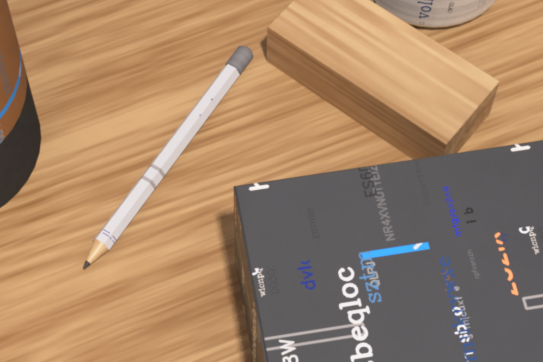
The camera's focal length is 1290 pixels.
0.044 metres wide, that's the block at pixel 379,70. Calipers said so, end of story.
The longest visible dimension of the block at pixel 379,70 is 0.091 metres.
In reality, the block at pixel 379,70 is 0.044 metres wide.
